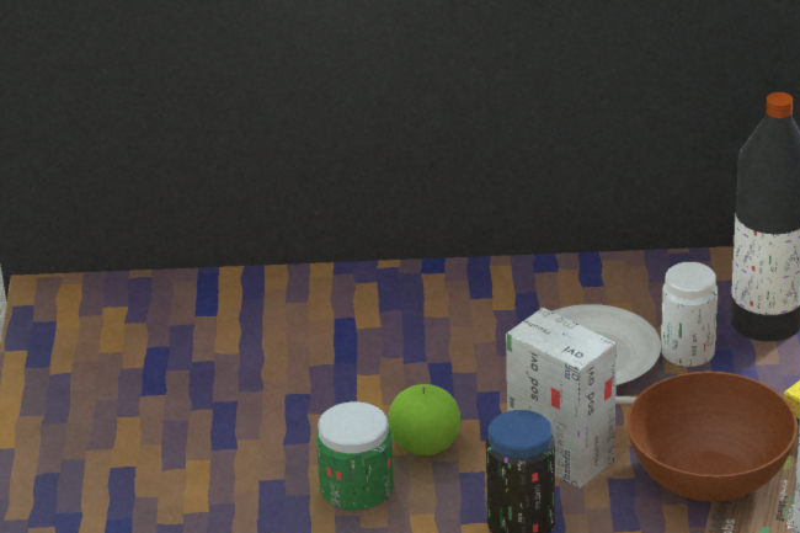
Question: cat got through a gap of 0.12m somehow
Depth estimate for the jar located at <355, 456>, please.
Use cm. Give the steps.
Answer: Physical span ~ 11.8 cm
Endpoints: (352, 402), (357, 509)
Apparent span = sqrt((357 - 352)**2 + (509 - 402)**2) = 107 px
Focal length ~ 2700 px
Distance from the camera = focal length * physical span / apparent span = 2700 * 11.8 / 107 = 297.8 cm
